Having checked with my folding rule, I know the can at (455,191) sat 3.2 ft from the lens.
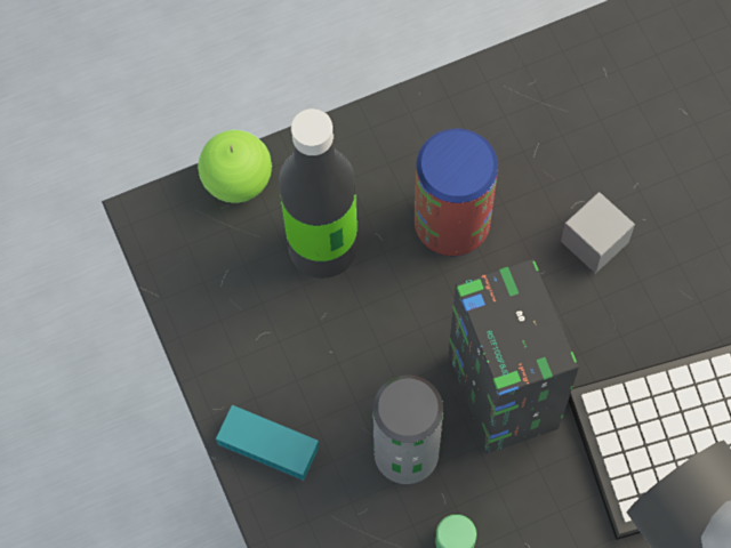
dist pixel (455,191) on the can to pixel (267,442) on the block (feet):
0.6
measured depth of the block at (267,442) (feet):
3.3
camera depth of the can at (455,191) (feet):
3.2
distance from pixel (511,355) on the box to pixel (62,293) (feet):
2.3
